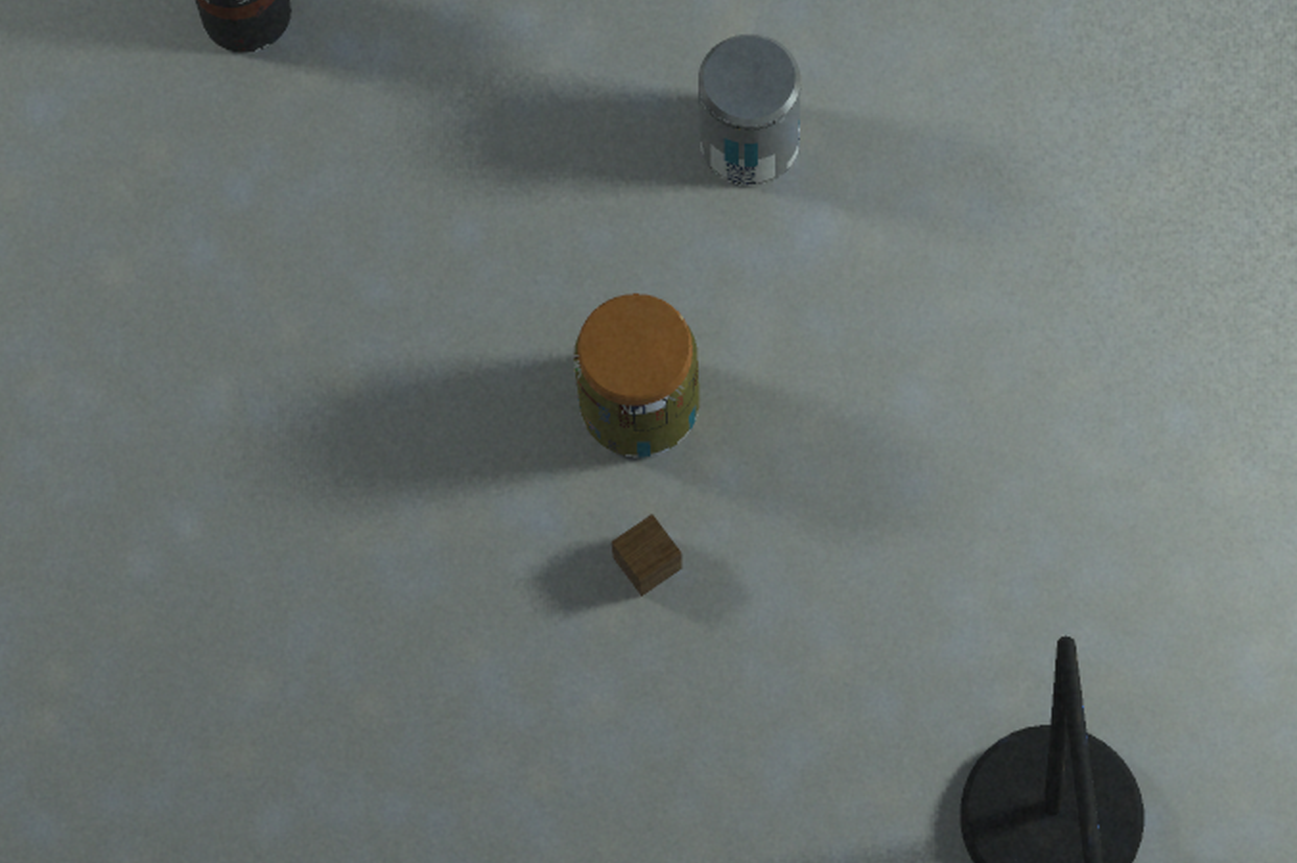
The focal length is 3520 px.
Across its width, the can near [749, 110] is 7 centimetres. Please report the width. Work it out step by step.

Real span = 7.0 cm (from the question)
So the width is 7.0 cm.
